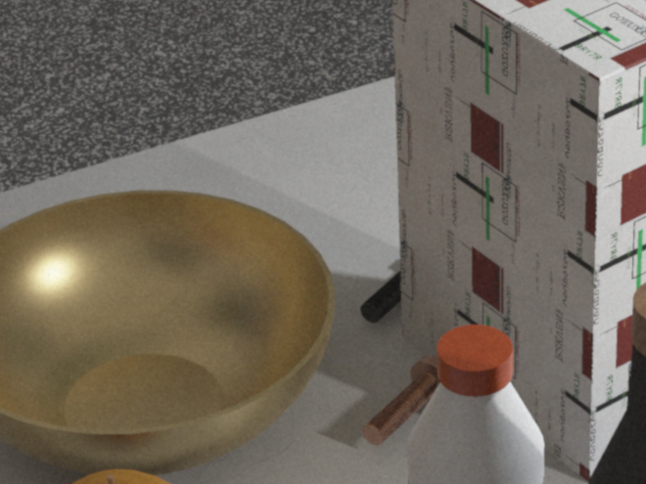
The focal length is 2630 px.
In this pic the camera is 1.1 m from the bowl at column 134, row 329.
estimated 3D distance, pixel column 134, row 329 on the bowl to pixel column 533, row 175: 0.214 m.
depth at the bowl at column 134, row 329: 1.1 m.
